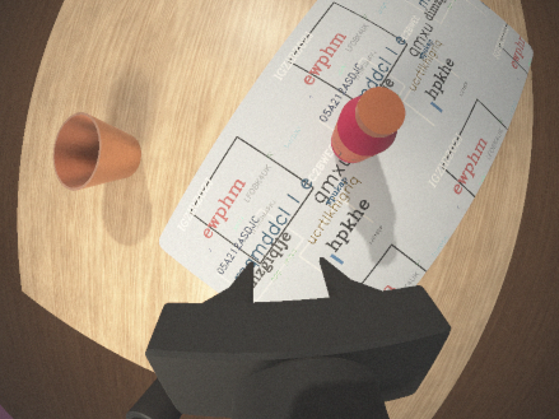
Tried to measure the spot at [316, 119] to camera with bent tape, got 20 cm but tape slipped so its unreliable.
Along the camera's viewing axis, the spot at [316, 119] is 28.7 cm out.
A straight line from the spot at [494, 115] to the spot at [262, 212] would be 31.8 cm long.
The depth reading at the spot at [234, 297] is 11.7 cm.
